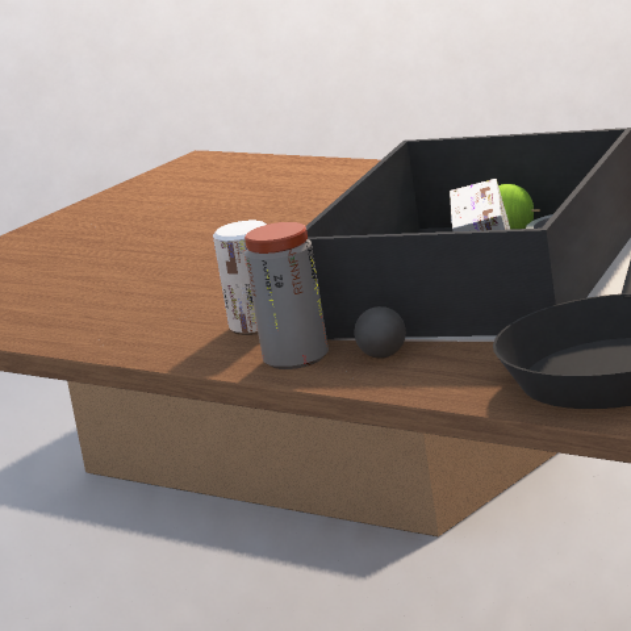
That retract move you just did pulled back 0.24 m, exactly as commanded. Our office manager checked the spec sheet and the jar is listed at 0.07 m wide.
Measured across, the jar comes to 0.07 m.
